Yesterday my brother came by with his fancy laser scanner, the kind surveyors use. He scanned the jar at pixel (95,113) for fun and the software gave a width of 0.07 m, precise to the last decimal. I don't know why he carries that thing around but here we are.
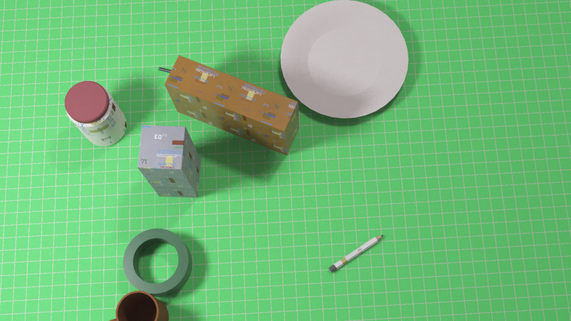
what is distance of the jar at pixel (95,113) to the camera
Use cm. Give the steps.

True size = 7.0 cm (your figure)
Edges: (78, 128), (112, 98)
Size in the image = √((112 − 78)² + (128 − 98)²) = 45 px
Focal length ≈ 830 px
Distance from the camera = focal length × true size / size in the image = 830 × 7.0 / 45 = 129.1 cm
